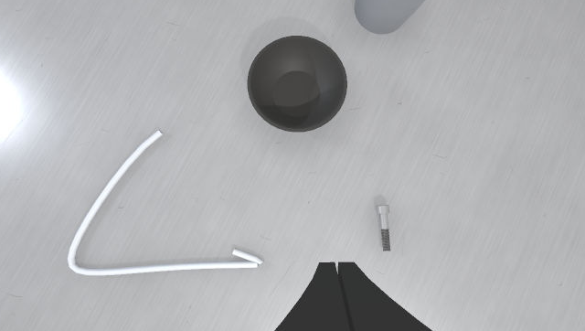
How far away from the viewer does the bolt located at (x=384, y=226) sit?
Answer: 33.3 cm
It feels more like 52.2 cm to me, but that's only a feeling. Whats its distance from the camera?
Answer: 33.3 cm
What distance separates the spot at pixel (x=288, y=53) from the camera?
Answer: 34.3 cm
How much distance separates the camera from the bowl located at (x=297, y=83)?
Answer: 35.4 cm
